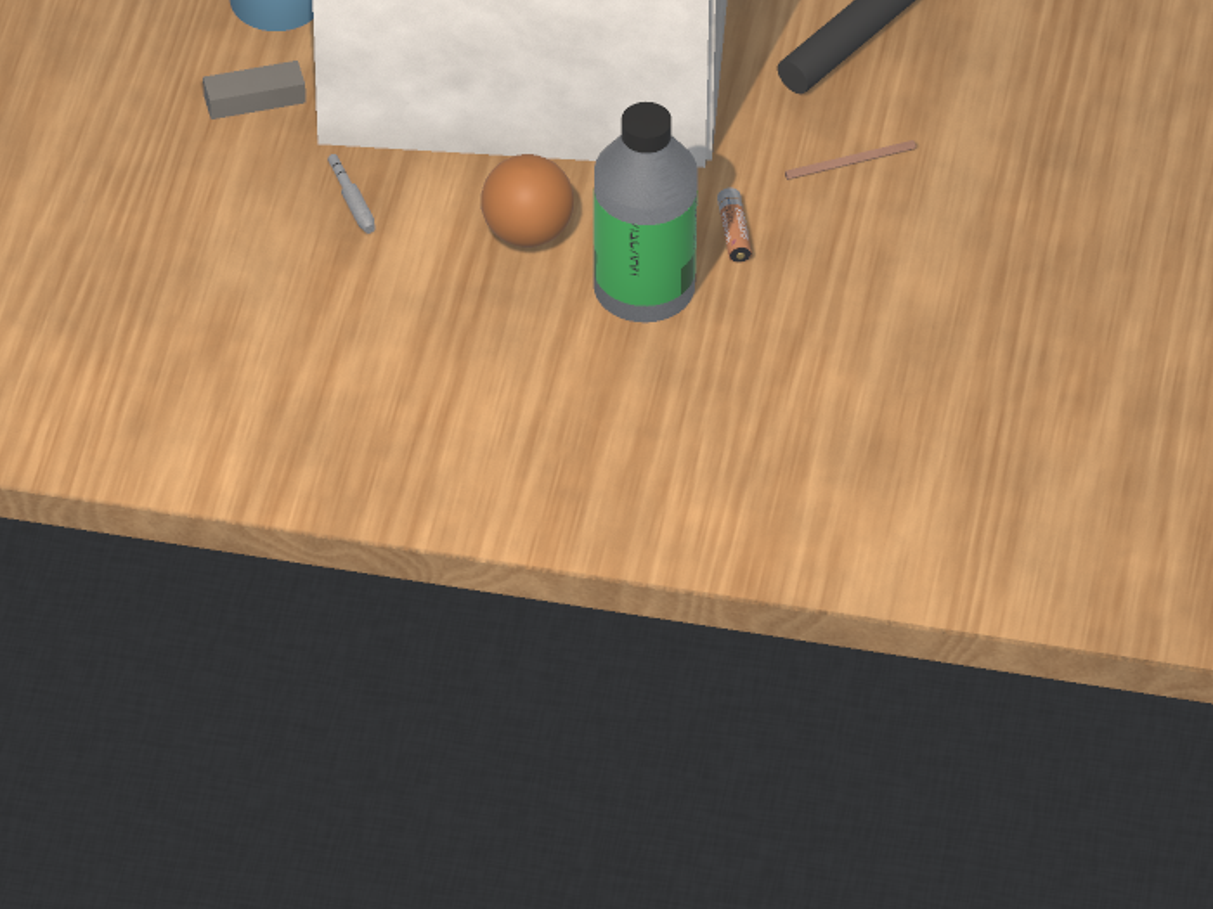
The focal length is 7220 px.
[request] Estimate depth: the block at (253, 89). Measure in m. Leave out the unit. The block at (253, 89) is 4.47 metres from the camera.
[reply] 4.47
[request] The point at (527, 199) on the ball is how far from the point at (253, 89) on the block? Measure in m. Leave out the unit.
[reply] 0.21
